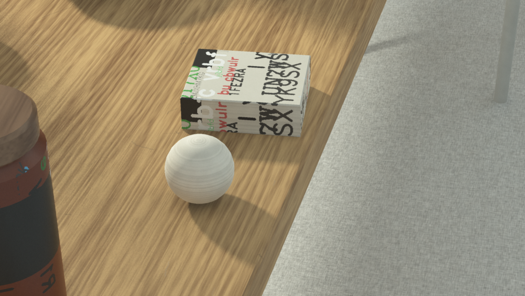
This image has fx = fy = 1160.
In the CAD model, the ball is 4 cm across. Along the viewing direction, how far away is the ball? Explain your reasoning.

Real size = 4.0 cm (given)
Edge pixels: (164, 168), (234, 168)
Apparent size = 234 - 164 = 70 px
Depth = focal length * real size / apparent size = 1160 * 4.0 / 70 = 66.3 cm
